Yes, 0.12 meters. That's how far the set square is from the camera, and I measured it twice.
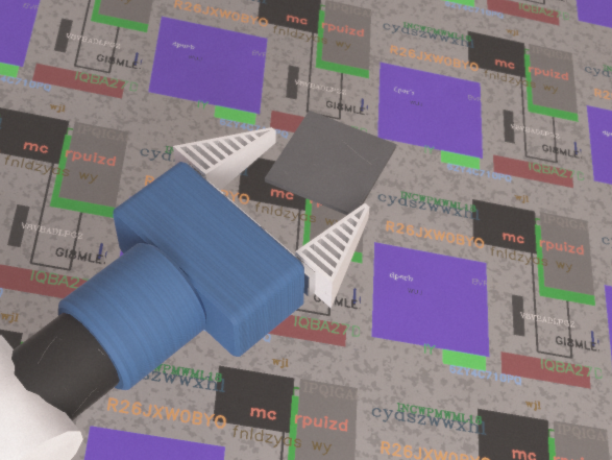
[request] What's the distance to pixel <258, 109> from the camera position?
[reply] ~1.054 meters
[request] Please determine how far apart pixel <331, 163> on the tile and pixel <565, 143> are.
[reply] ~0.363 meters
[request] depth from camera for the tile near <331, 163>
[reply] ~0.824 meters
